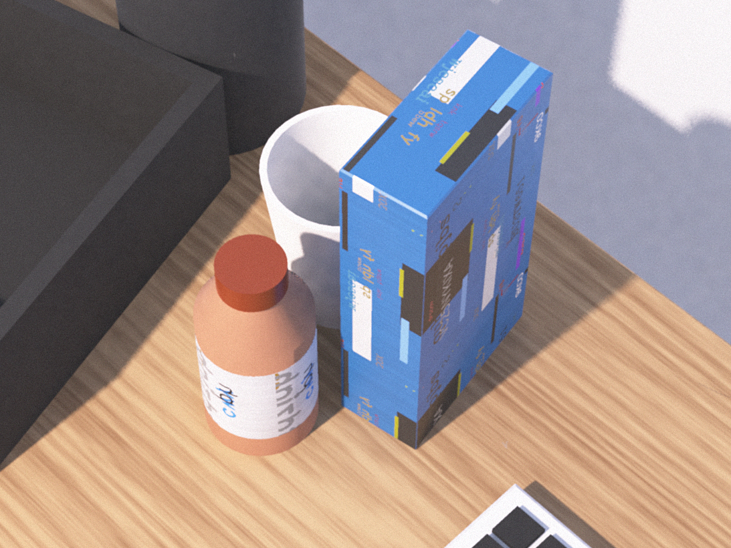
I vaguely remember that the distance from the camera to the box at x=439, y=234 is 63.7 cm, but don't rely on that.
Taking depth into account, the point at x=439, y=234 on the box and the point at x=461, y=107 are 5.2 cm apart.
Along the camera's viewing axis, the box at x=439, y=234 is 72.1 cm out.
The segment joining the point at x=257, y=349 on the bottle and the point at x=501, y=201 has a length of 11.7 cm.
